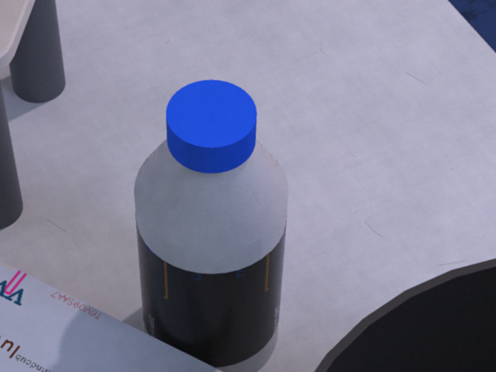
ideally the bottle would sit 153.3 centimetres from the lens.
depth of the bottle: 45.6 centimetres
